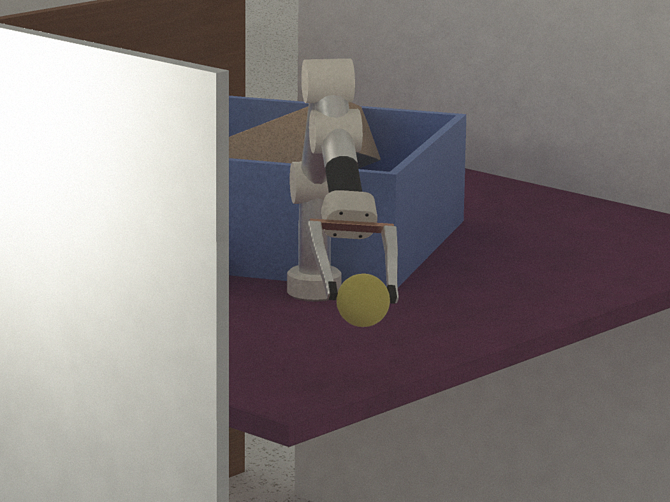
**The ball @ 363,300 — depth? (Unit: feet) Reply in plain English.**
Relative to the camera, the ball @ 363,300 sits at a depth of 10.1 feet.

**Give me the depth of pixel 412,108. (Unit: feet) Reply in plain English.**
In camera coordinates, pixel 412,108 has a depth of 14 feet.

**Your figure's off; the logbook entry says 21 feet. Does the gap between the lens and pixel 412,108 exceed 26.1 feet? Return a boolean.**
False

